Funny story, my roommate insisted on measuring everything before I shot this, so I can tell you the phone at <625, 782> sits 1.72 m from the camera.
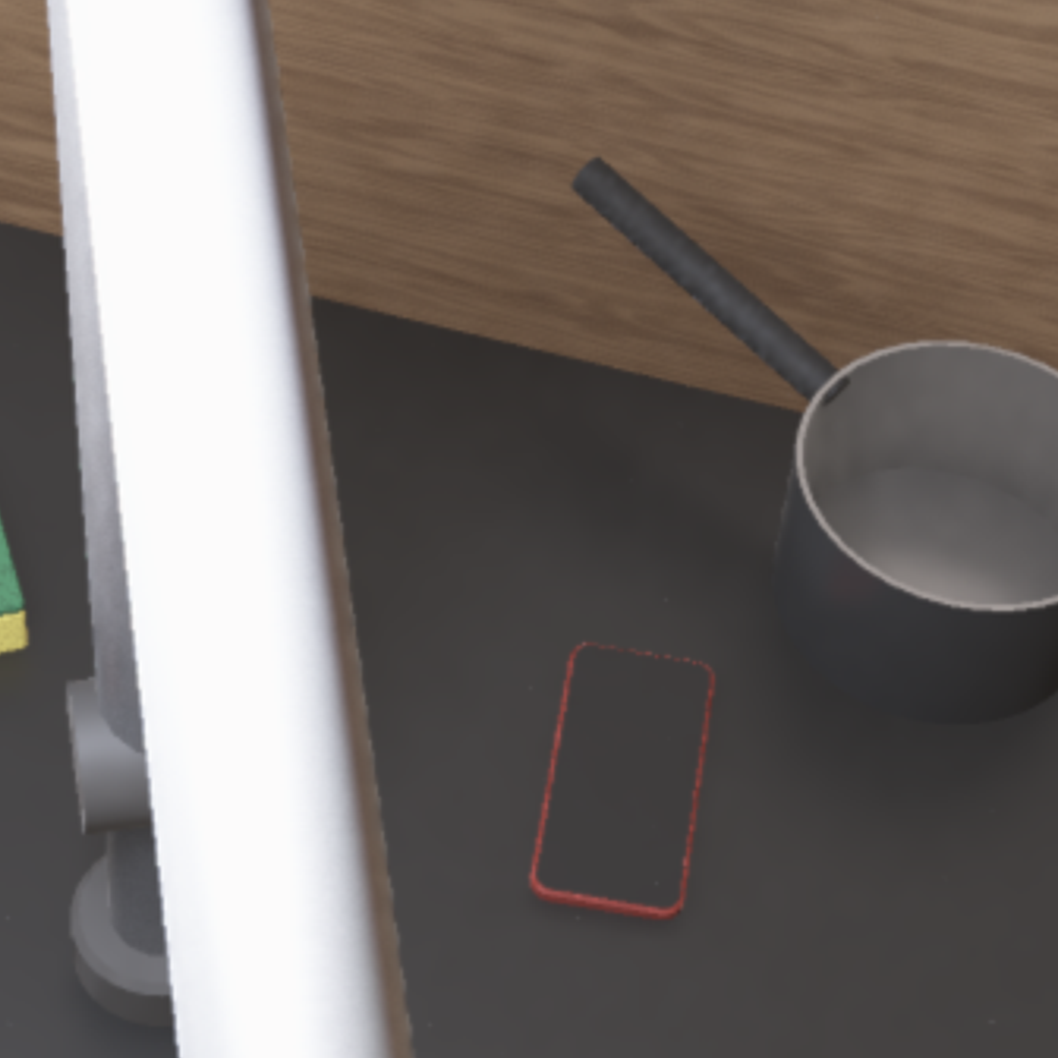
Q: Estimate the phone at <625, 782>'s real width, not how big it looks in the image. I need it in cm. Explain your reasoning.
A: Distance: about 172.0 cm (from the question)
Opposite edges: (552, 769), (698, 794)
Span in the image = sqrt((698 - 552)^2 + (794 - 769)^2) = 148 px
Focal length: about 2920 px
True span = distance * span in the image / focal length = 172.0 * 148 / 2920 = 8.7 cm
